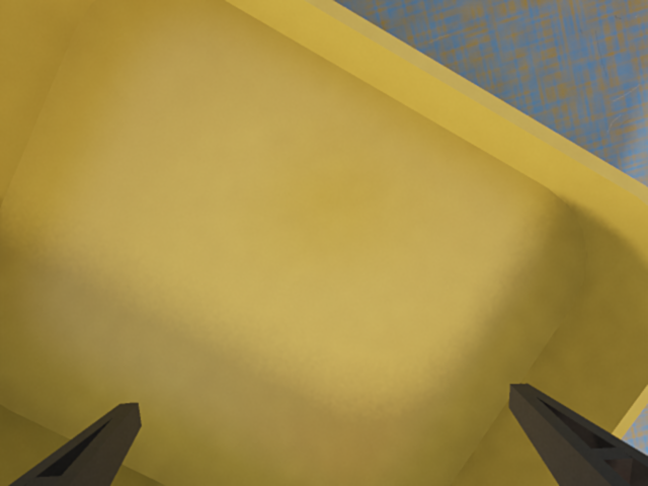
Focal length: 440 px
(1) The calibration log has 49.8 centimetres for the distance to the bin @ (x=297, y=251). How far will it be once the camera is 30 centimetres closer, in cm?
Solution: 19.8 centimetres.
